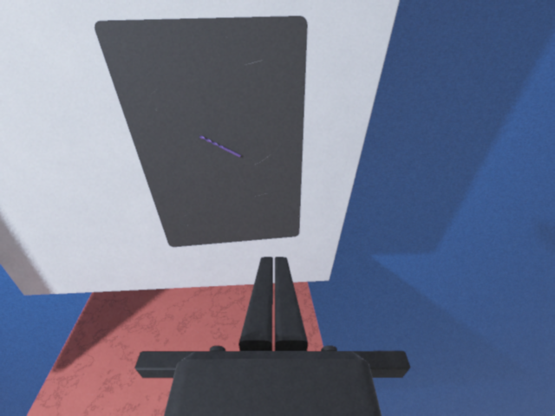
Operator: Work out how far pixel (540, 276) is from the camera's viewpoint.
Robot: About 1.86 metres.
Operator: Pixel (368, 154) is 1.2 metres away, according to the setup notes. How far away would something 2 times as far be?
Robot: 2.4 metres.
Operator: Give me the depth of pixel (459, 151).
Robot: About 1.24 metres.
